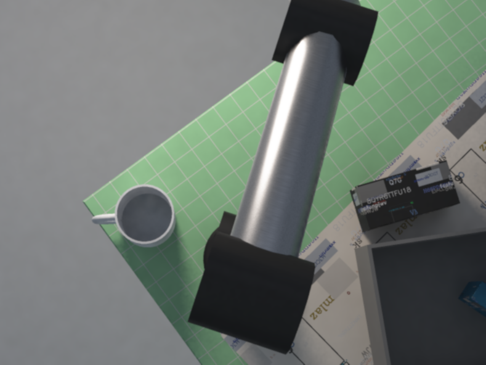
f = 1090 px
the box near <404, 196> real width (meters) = 0.07
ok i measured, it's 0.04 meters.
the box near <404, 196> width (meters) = 0.04
